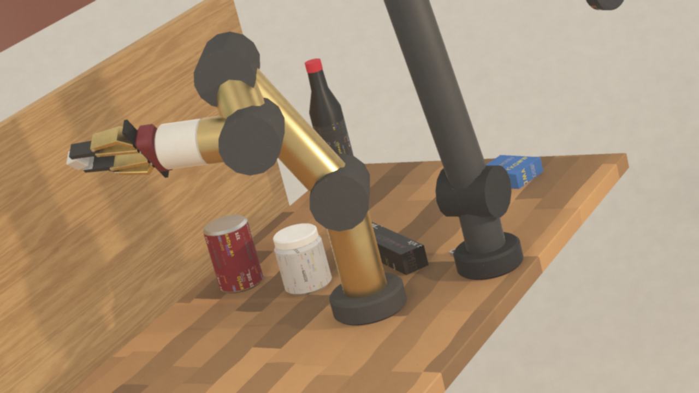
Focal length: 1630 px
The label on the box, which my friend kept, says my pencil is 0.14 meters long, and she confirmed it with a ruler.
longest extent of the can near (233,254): 0.13 meters
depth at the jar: 2.52 meters
